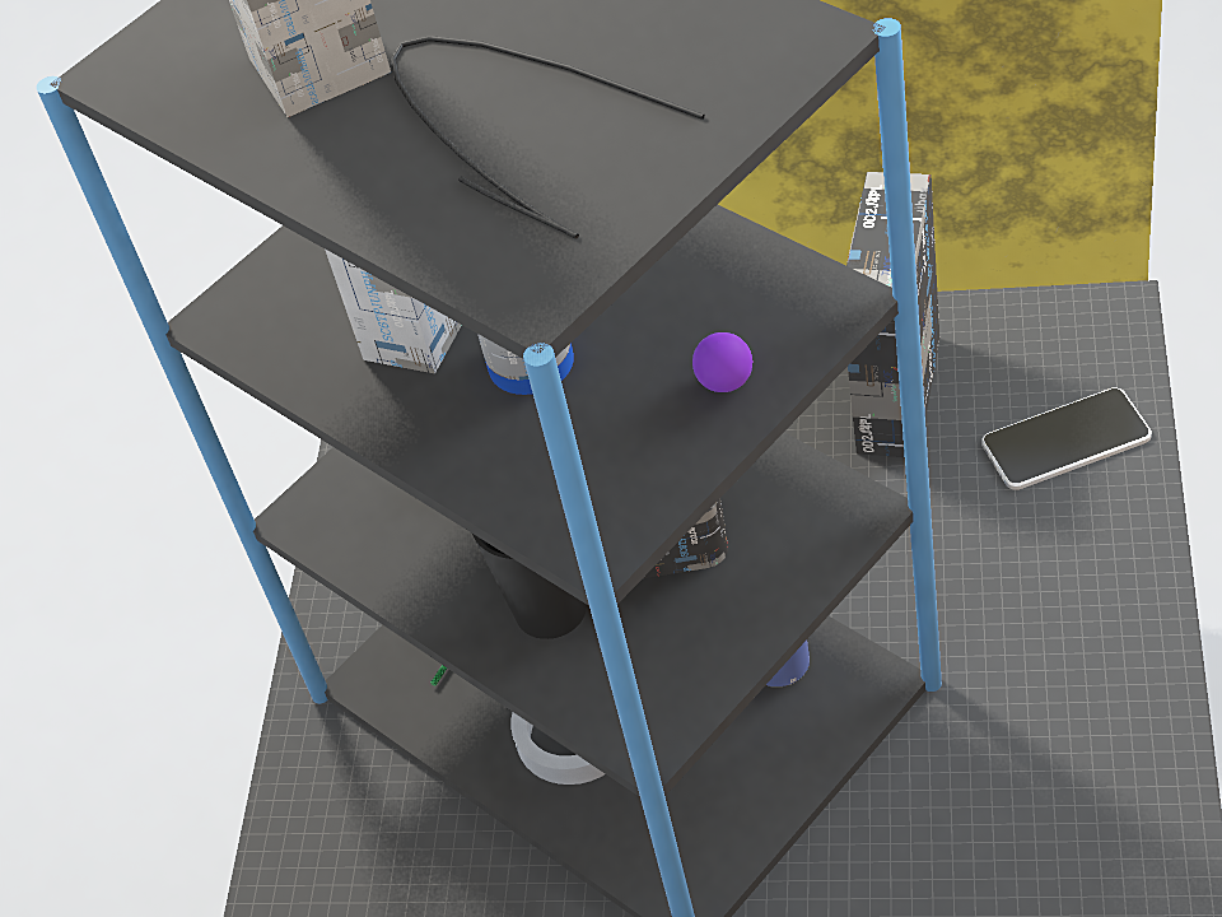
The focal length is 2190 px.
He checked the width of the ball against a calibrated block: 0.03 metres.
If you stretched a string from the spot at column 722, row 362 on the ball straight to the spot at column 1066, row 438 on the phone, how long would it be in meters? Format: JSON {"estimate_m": 0.51}
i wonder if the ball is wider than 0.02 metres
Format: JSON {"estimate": true}
